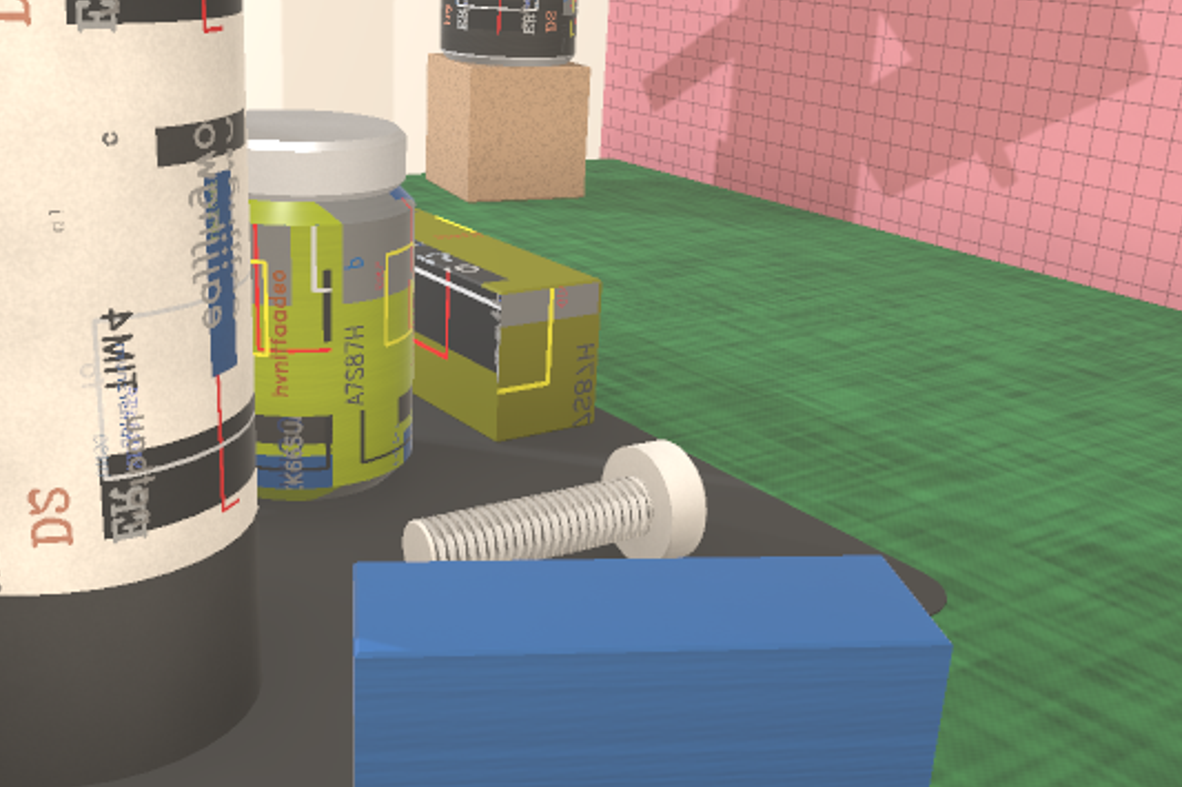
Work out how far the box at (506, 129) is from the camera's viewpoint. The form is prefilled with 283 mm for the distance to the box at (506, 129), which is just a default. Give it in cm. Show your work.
True size ≈ 9.1 cm
Edges: (427, 126), (587, 133)
Apparent size = √((587 - 427)² + (133 - 126)²) = 160 px
Focal length ≈ 1460 px
Distance = focal length × true size / apparent size = 1460 × 9.1 / 160 = 83.0 cm
